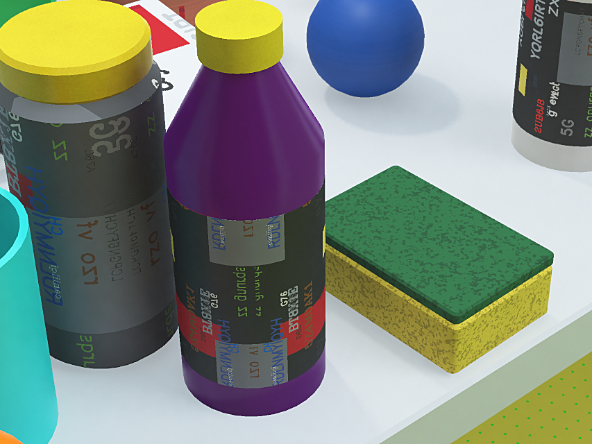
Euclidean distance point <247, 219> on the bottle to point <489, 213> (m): 0.2
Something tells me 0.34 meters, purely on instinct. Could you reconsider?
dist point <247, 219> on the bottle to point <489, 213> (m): 0.2
